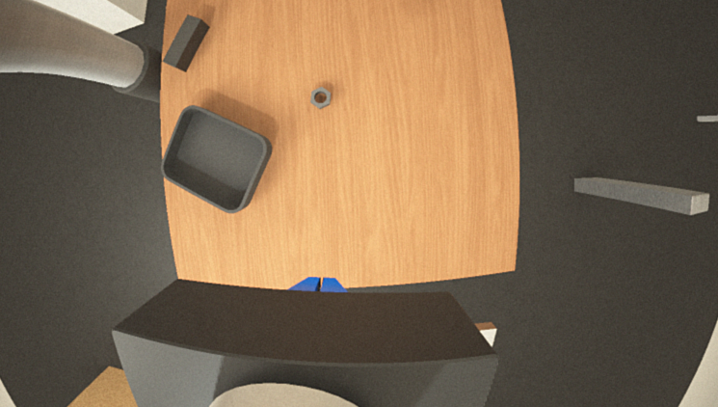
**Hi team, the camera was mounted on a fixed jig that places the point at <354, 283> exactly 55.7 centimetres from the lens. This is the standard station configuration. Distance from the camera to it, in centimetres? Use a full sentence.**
The depth of the point at <354, 283> is 55.7 centimeters.

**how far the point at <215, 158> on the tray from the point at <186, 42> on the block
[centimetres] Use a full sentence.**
A straight line from the point at <215, 158> on the tray to the point at <186, 42> on the block would be 22.1 centimeters long.

